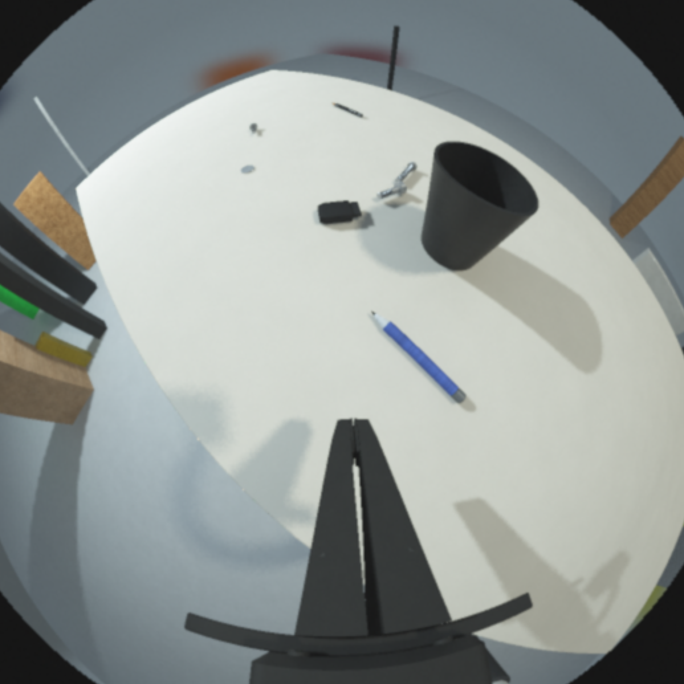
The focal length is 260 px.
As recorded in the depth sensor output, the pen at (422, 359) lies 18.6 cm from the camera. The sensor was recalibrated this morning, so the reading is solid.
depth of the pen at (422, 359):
18.6 cm.
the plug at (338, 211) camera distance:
22.6 cm.
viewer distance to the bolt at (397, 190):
24 cm.
